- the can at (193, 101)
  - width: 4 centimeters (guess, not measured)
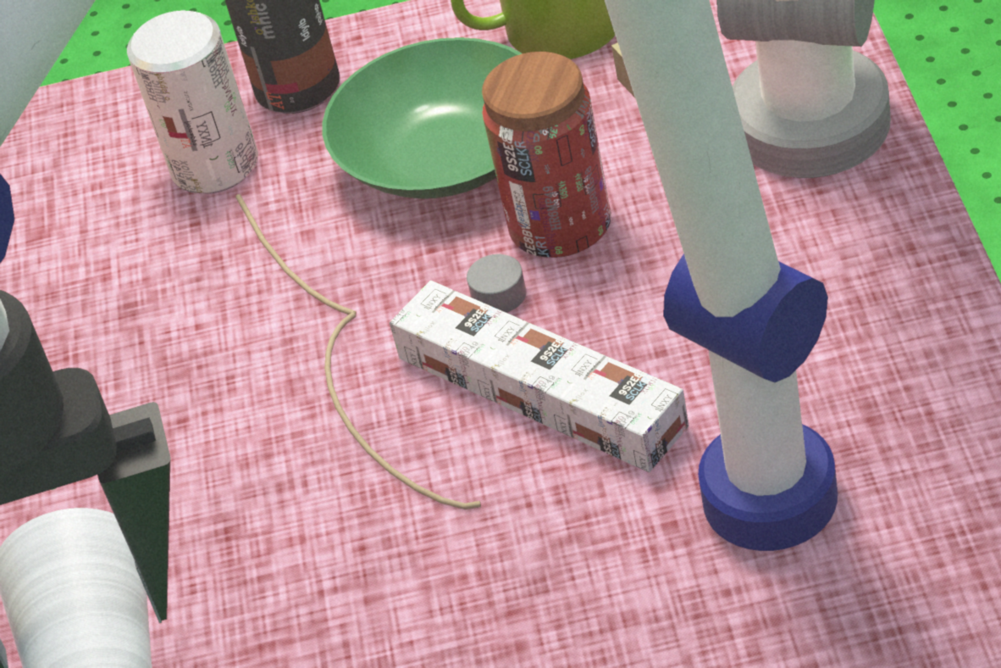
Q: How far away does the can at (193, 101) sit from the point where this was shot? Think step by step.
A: Physical span ≈ 6.5 cm
Edge pixels: (149, 116), (237, 87)
Span in pixels = √((237 − 149)² + (116 − 87)²) = 93 px
Focal length ≈ 2360 px
Depth = focal length × physical span / span in pixels = 2360 × 6.5 / 93 = 164.9 cm
